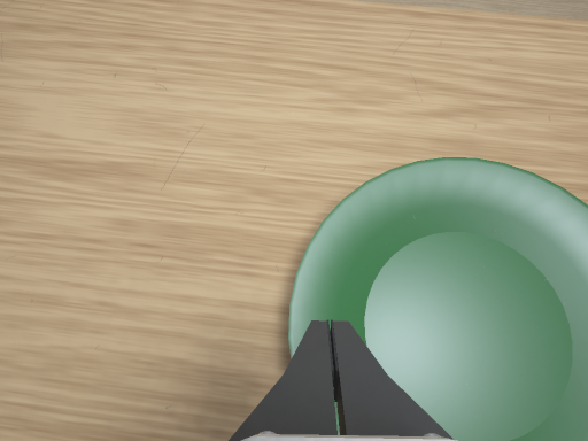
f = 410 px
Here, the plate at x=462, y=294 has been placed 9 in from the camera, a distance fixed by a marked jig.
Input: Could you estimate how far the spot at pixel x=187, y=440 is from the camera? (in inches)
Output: ~8 in
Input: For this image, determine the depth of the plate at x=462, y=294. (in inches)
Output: 9 in
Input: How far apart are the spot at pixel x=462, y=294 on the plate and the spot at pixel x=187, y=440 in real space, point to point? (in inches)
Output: ~7 in
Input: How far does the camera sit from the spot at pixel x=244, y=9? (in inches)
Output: ~12 in
